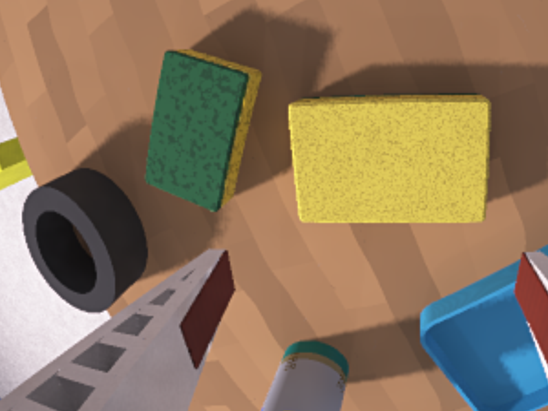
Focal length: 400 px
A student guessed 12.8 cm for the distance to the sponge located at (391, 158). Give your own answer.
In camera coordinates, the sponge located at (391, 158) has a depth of 21.5 cm.
